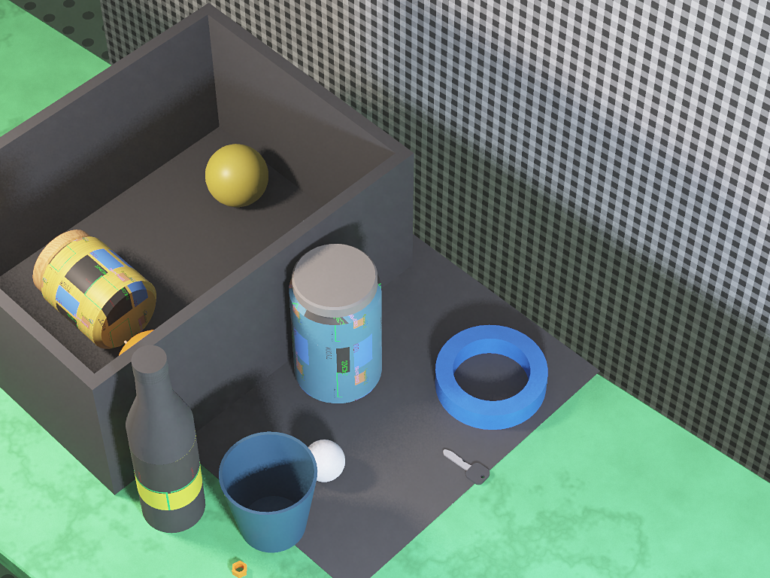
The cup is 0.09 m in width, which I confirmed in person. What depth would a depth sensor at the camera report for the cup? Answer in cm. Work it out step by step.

Actual span ≈ 9.0 cm (your figure)
Endpoints: (219, 480), (311, 501)
Apparent span = sqrt((311 - 219)^2 + (501 - 480)^2) = 94 px
Focal length ≈ 1880 px
Depth = focal length * actual span / apparent span = 1880 * 9.0 / 94 = 180.0 cm
